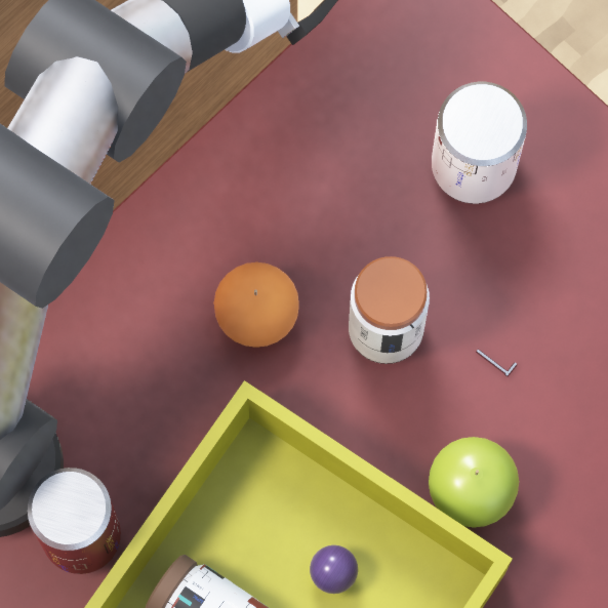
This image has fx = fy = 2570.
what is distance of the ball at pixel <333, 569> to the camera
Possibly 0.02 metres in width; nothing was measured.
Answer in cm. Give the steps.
Actual size ≈ 3.8 cm
Endpoints: (310, 569), (357, 569)
Apparent size = 357 - 310 = 47 px
Depth = focal length × actual size / apparent size = 2570 × 3.8 / 47 = 207.8 cm
